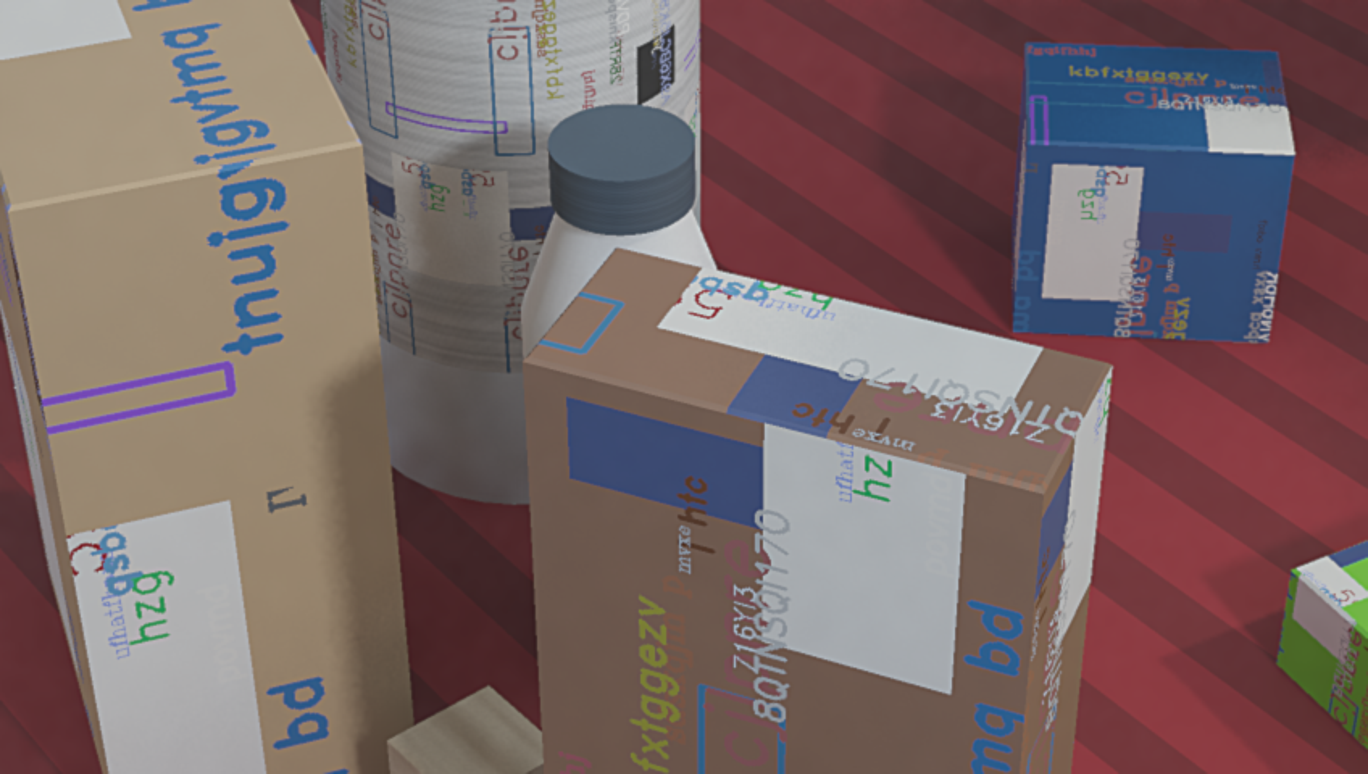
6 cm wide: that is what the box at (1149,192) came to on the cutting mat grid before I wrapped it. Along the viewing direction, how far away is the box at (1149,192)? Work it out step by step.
Actual size = 6.0 cm (given)
Opposite edges: (1015, 186), (1287, 198)
Apparent size = sqrt((1287 - 1015)^2 + (198 - 186)^2) = 272 px
Focal length: about 2810 px
Distance = focal length * actual size / apparent size = 2810 * 6.0 / 272 = 62.0 cm
